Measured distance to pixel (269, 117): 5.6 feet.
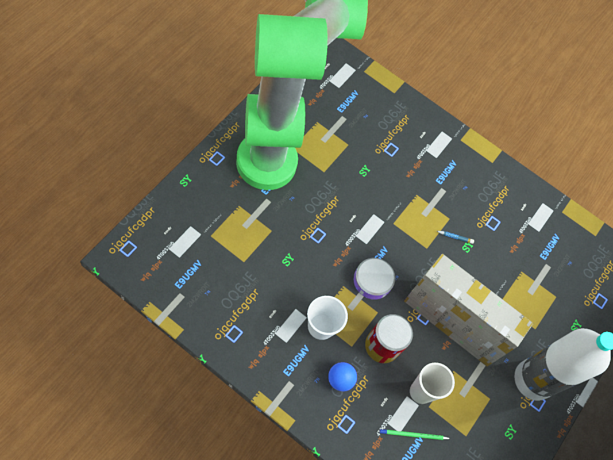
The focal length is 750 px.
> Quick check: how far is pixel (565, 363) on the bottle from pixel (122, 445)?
4.6 feet
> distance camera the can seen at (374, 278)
6.1 feet
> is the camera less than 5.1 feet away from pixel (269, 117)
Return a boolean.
False
